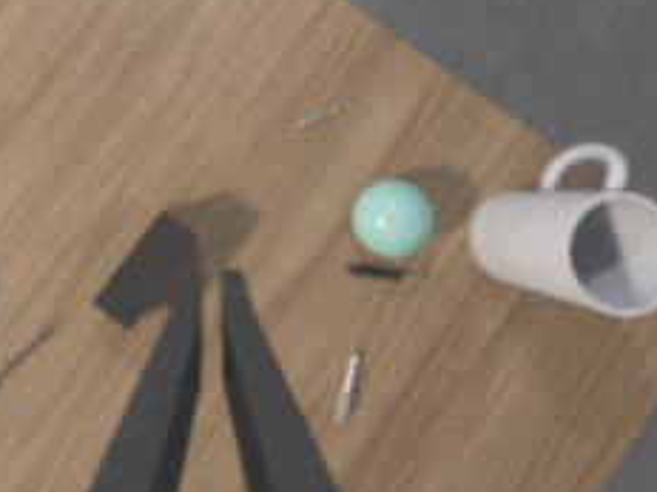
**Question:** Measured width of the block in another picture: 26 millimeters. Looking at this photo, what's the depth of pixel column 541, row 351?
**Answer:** 508 millimeters

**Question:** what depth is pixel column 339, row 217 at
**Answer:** 458 millimeters

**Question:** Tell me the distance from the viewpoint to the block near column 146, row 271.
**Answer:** 381 millimeters

